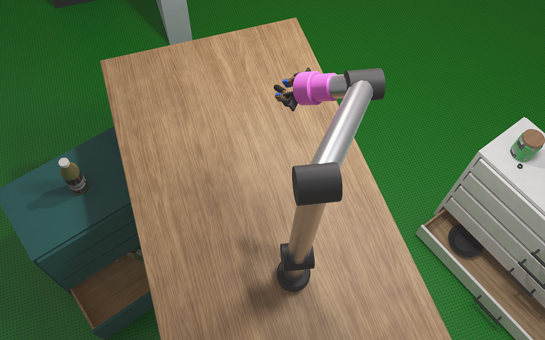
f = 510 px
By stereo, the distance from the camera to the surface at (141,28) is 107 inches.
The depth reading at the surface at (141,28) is 107 inches.
